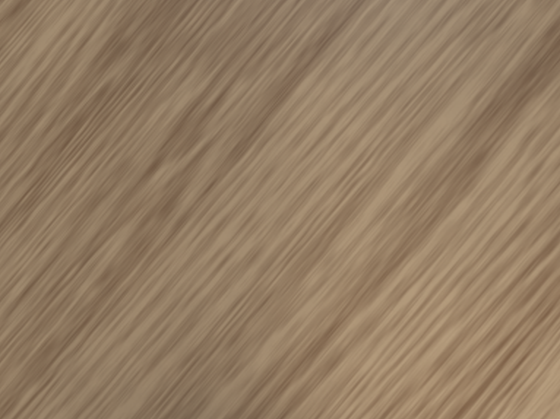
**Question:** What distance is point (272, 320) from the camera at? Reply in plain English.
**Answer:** Estimated at 24.7 cm.

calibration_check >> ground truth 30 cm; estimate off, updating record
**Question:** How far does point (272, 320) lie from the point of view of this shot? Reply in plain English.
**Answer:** That's 30 cm.

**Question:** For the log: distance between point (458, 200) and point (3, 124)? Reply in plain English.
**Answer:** It comes to 19.5 cm.

